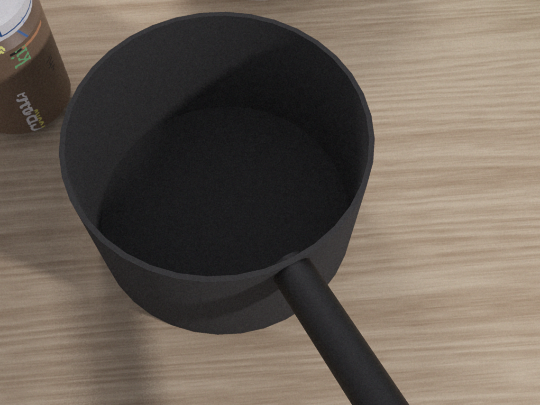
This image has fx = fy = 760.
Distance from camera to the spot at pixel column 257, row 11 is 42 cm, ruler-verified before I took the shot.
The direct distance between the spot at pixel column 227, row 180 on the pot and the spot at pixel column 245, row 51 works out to 6 cm.
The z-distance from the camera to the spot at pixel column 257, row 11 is 42 cm.
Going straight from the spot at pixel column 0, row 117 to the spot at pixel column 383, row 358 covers 21 cm.
